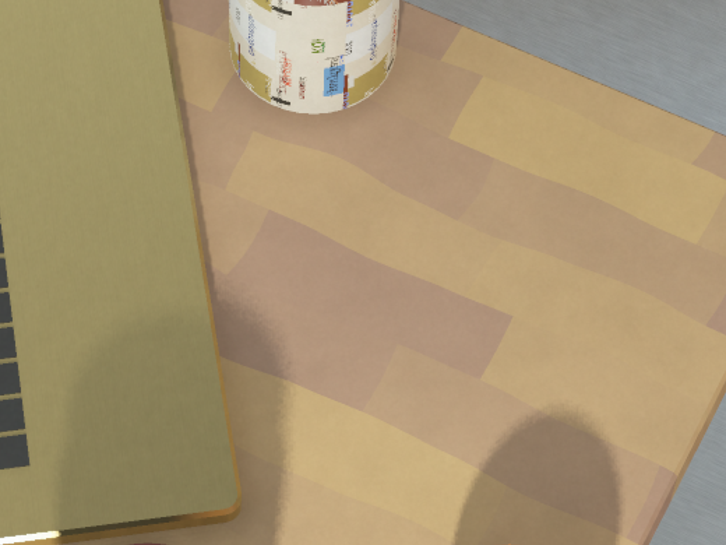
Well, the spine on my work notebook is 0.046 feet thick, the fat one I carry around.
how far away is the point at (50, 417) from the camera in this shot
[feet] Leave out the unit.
4.5

